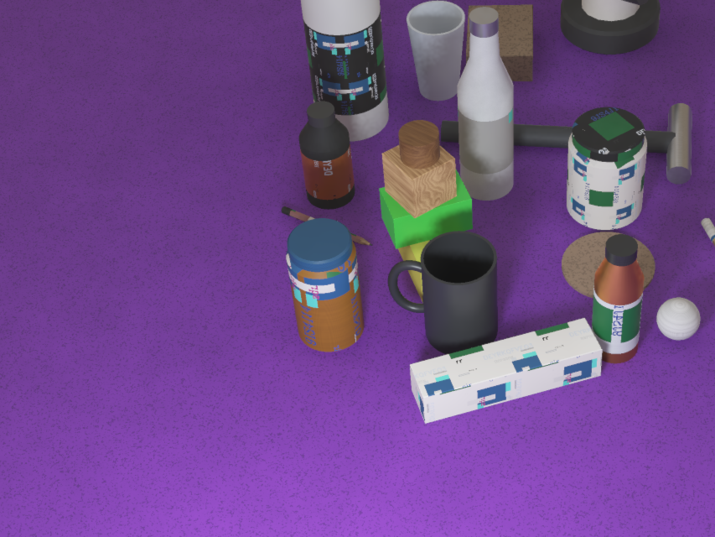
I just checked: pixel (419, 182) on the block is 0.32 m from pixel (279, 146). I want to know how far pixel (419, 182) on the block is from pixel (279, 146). 0.32 m
